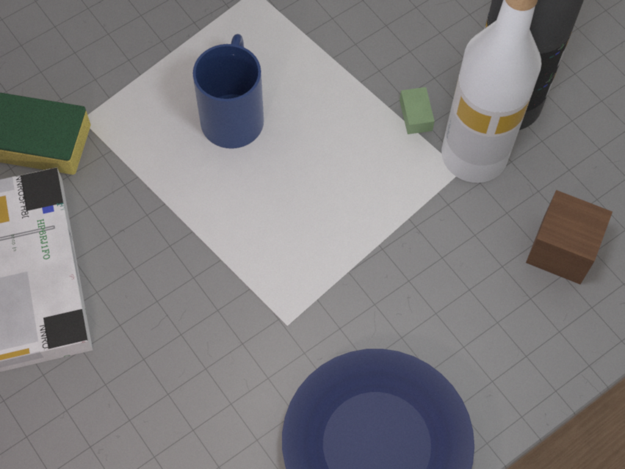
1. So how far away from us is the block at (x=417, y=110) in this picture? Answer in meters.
1.232 m
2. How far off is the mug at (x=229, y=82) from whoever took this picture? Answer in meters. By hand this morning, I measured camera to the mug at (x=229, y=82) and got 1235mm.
1.235 m
